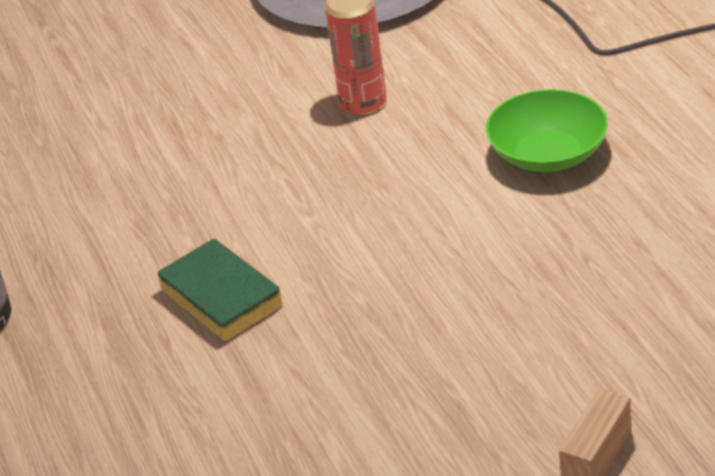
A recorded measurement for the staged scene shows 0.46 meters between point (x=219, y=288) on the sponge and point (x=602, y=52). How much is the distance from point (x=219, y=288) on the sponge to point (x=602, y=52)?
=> 0.46 meters
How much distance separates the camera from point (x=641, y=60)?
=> Approx. 1.73 meters
